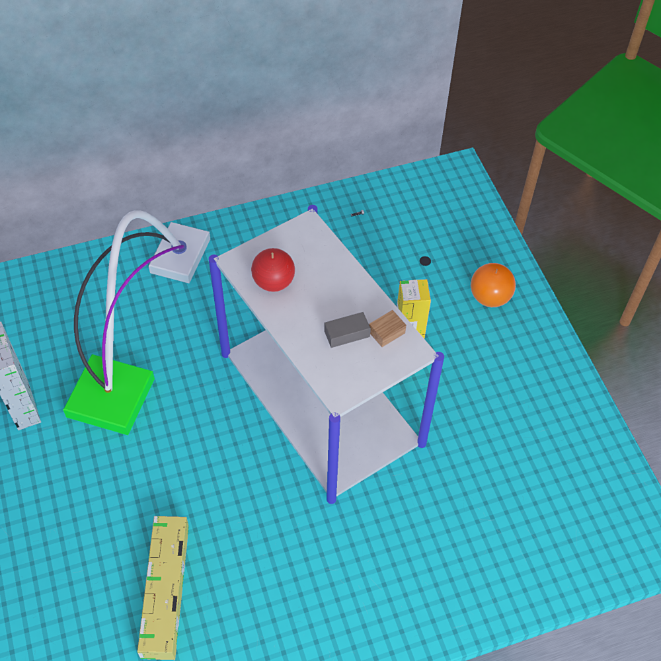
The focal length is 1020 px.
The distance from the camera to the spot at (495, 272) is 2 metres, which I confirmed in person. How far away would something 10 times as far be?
20 metres.

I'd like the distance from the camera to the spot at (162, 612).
1.66 metres.

